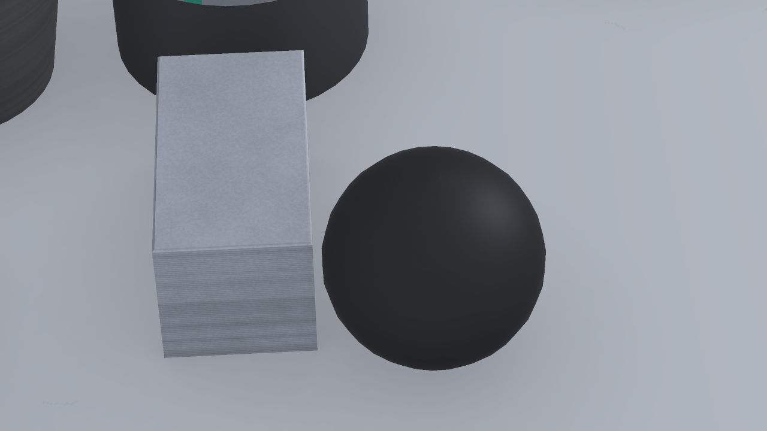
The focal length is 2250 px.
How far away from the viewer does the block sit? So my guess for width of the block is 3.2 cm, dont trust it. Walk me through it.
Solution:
Real size ≈ 4.0 cm
Edges: (153, 207), (310, 200)
Apparent size = √((310 − 153)² + (207 − 200)²) = 157 px
Depth = focal length × real size ÷ apparent size = 2250 × 4.0 ÷ 157 = 57.3 cm
